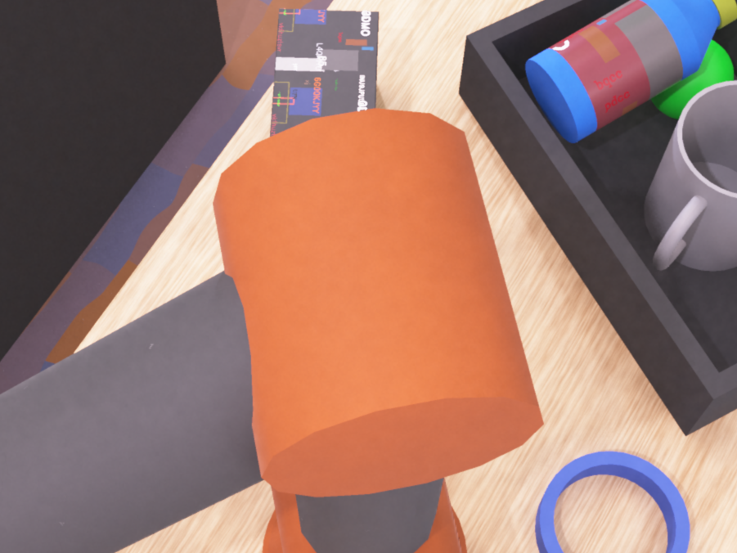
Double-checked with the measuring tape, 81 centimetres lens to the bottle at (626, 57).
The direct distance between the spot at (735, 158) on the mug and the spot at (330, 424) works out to 57 centimetres.
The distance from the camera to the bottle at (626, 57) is 81 centimetres.
